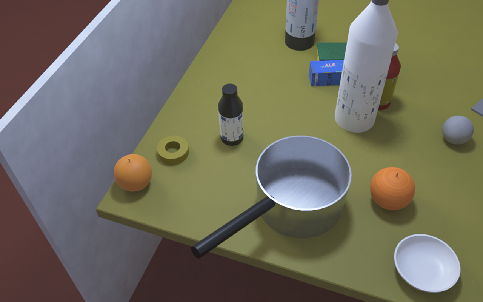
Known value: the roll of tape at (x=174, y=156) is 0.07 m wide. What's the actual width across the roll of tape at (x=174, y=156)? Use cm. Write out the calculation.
Real size: about 7.0 cm (your figure)
There's nothing to calculate: the width is 7.0 cm.
